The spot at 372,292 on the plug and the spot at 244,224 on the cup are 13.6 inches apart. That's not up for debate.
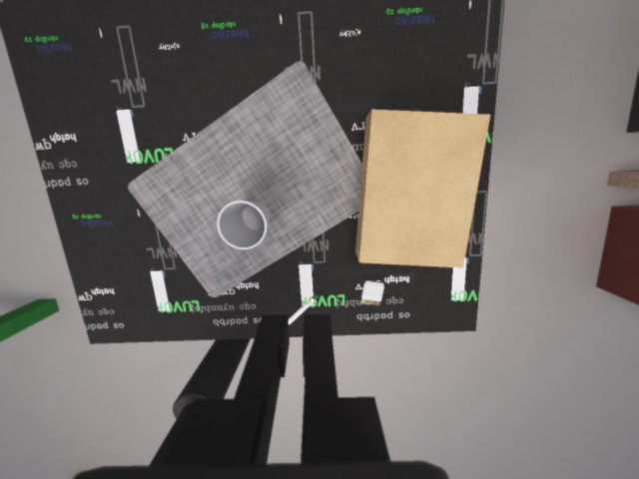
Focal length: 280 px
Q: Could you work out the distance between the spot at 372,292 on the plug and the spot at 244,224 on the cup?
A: I get 13.6 inches.
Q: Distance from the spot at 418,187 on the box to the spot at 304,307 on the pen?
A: Straight line: 15.2 inches.
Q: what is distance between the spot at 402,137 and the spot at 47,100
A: I get 29.6 inches.
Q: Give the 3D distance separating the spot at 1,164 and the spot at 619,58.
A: 136.6 inches
